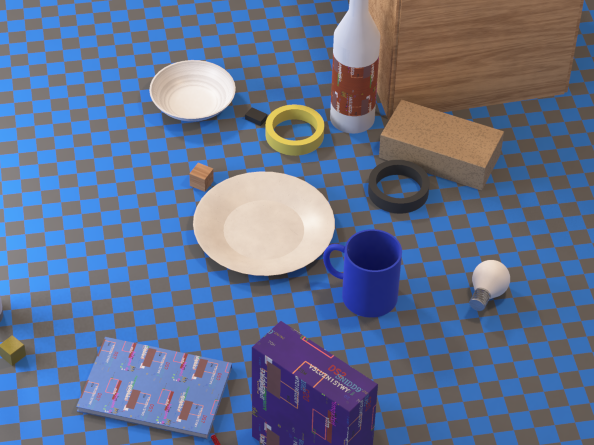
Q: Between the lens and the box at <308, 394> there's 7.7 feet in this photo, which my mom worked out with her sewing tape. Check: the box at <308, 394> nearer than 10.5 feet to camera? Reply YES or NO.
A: YES
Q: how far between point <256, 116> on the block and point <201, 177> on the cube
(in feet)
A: 0.6 feet
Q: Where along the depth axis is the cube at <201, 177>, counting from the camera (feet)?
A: 9.3 feet
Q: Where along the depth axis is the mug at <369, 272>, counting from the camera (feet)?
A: 8.5 feet
